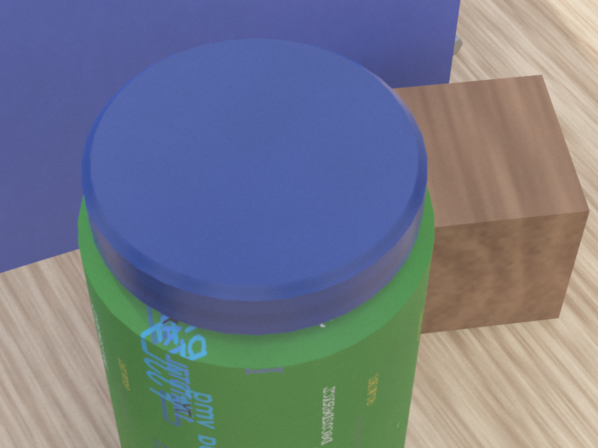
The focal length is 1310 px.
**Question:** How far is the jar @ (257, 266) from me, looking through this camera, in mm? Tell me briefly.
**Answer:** Estimated at 236mm.

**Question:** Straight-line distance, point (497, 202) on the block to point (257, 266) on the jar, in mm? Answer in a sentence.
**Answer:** I get 147mm.

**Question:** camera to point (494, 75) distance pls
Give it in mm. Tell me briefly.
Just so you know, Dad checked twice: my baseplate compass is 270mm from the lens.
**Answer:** Close to 475mm.

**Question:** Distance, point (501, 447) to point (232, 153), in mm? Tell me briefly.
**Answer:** Around 167mm.

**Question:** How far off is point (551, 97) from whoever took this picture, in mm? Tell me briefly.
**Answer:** Somewhere near 469mm.

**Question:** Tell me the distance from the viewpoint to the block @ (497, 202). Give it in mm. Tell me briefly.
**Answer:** 369mm, roughly.

